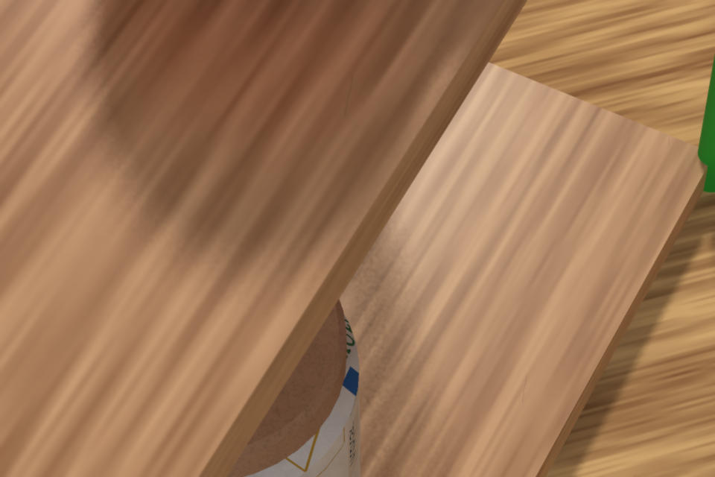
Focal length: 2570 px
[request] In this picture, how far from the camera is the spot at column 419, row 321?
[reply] approximately 88.2cm
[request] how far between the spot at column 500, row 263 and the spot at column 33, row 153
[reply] approximately 36.7cm
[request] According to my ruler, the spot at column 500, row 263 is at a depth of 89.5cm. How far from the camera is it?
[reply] 89.5cm
